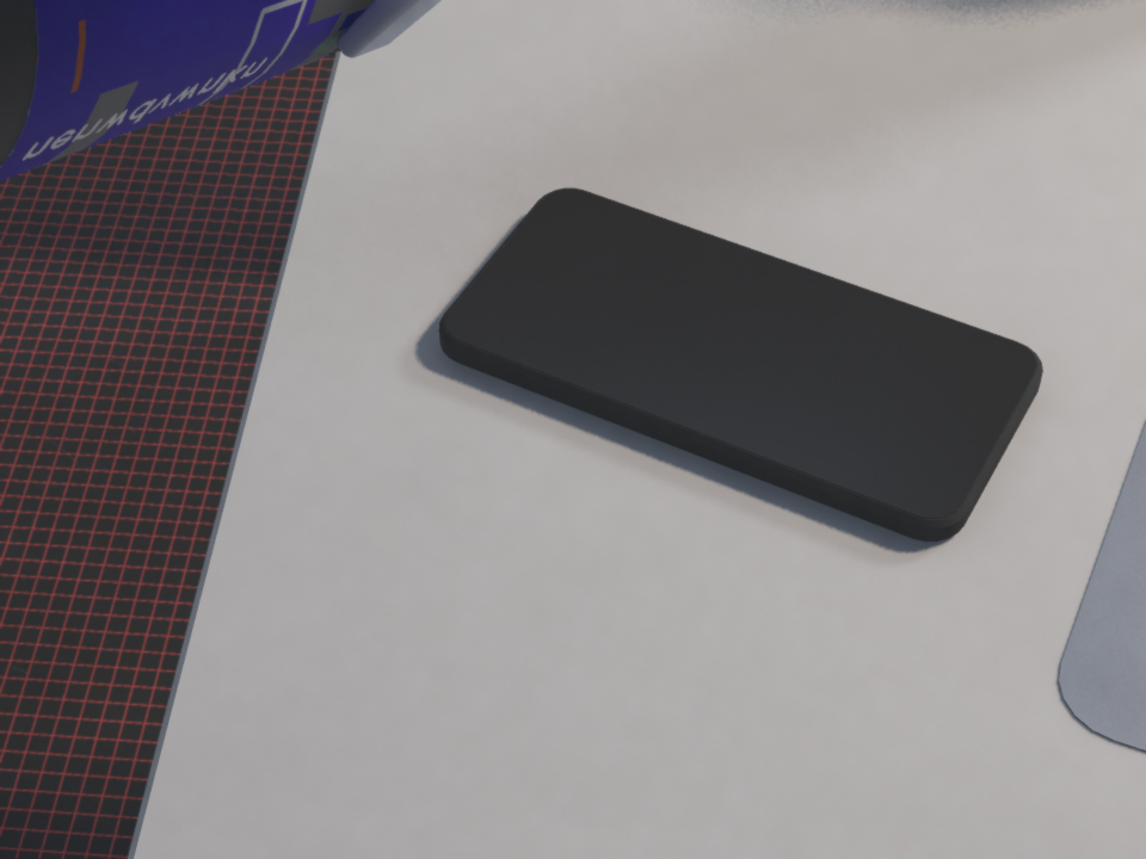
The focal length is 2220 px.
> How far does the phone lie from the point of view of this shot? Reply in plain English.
23.5 inches, roughly.
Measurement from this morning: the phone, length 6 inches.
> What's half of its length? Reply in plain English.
Going by the figure you gave, it's 3 inches.
